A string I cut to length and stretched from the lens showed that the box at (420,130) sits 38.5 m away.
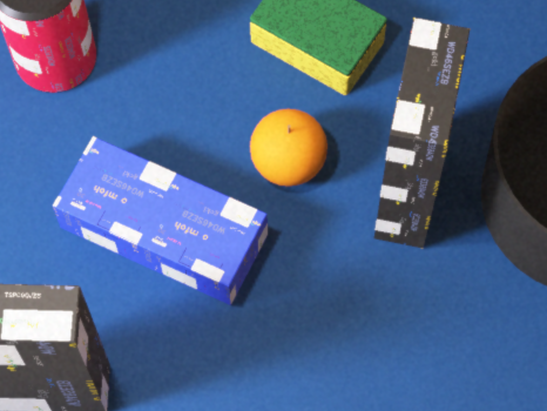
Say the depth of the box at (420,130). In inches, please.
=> That 38.5 m doesn't fit this picture. I'd estimate 38.5 inches.
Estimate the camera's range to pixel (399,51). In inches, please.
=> around 47.9 inches
